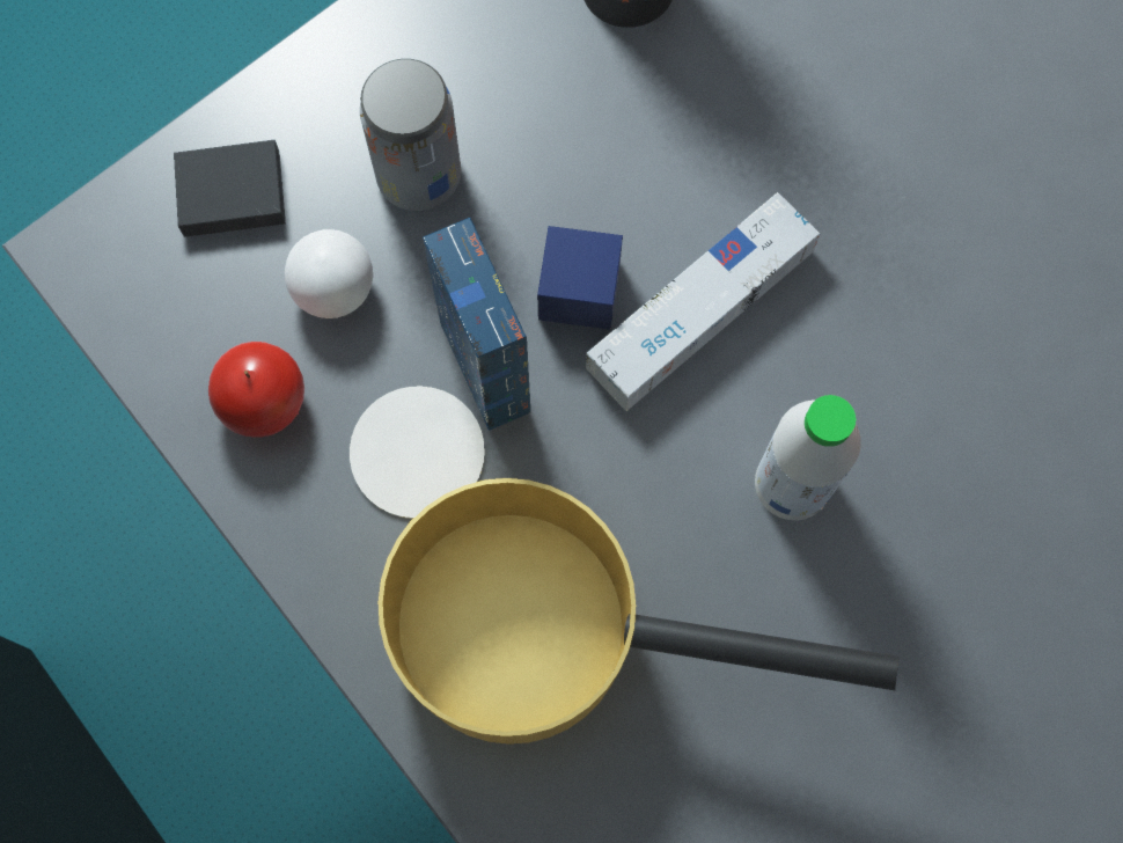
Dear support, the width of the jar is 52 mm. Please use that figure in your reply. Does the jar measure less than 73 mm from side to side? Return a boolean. true
